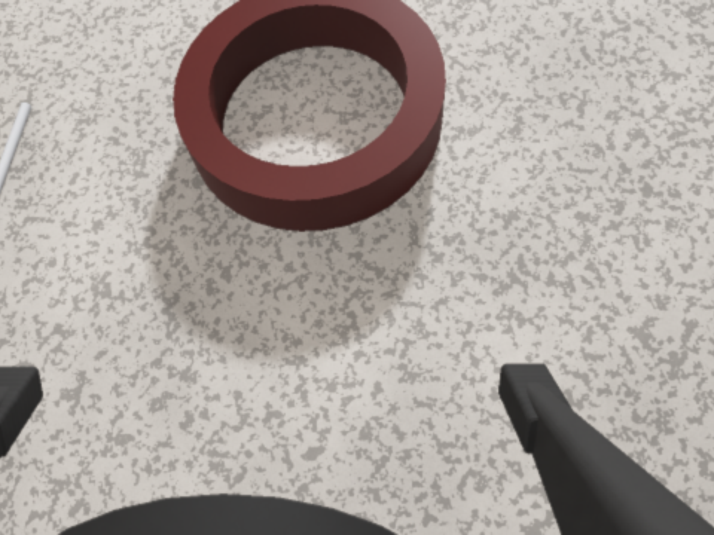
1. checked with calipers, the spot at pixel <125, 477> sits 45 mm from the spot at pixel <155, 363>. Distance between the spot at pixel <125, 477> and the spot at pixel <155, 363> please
45 mm.
